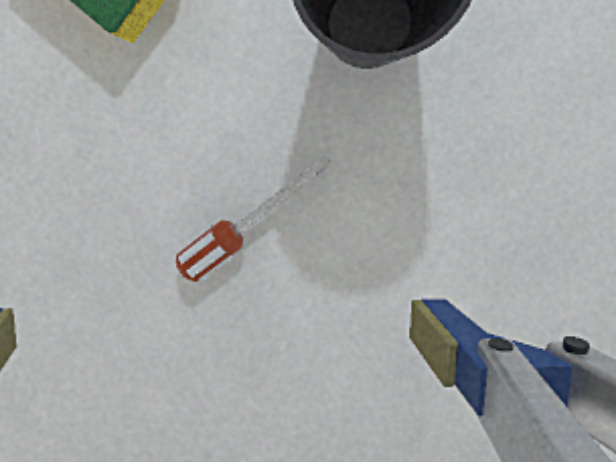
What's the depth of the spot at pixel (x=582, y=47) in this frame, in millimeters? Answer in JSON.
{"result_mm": 307}
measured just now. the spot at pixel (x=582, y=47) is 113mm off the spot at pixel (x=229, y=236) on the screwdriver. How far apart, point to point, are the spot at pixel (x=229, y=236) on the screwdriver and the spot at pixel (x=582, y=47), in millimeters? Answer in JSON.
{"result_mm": 113}
